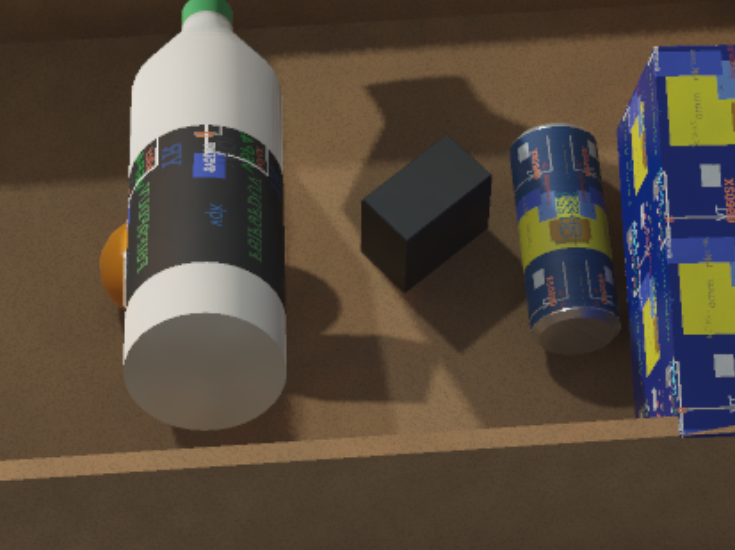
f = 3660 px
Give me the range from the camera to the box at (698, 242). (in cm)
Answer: Looks like 198 cm.
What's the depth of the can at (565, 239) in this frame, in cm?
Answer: Roughly 215 cm.
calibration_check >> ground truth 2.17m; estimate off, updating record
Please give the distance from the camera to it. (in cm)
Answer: The depth is 217 cm.
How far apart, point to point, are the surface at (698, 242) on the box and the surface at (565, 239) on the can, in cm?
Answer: It comes to 18 cm.
